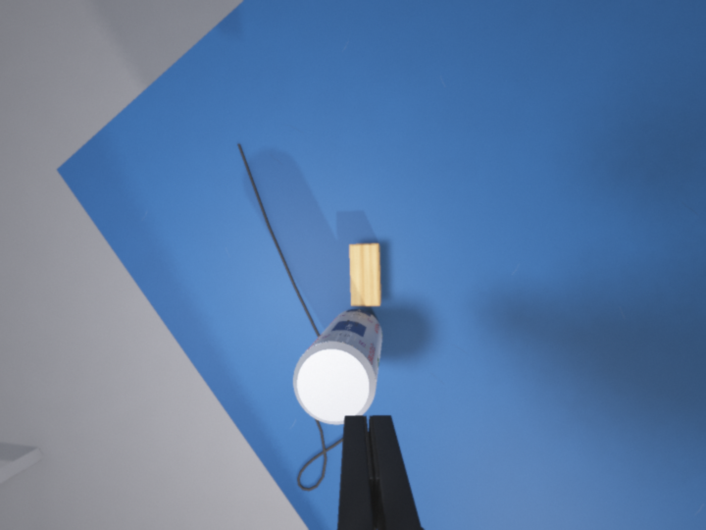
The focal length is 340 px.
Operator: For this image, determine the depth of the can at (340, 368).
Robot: 207 mm
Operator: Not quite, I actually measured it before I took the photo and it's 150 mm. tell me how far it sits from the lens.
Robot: 150 mm
